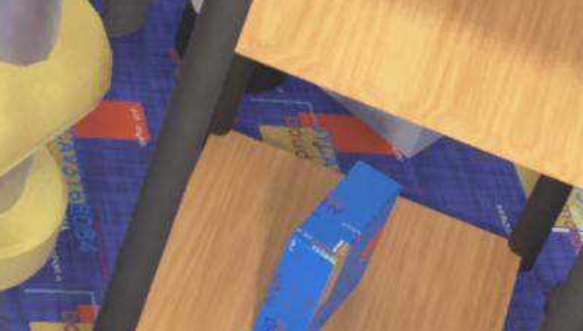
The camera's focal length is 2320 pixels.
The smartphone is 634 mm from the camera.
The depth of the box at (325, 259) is 1219 mm.
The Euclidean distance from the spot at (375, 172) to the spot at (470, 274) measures 117 mm.
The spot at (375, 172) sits 1278 mm from the camera.
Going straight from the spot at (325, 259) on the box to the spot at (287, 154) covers 181 mm.
